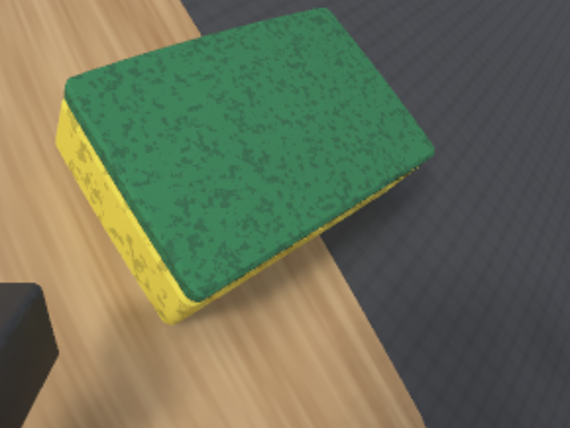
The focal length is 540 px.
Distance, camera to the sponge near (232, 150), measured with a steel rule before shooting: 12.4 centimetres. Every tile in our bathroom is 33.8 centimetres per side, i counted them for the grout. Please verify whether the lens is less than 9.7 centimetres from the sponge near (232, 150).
no
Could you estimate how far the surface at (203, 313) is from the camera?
13.4 centimetres
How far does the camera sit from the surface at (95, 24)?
15.6 centimetres
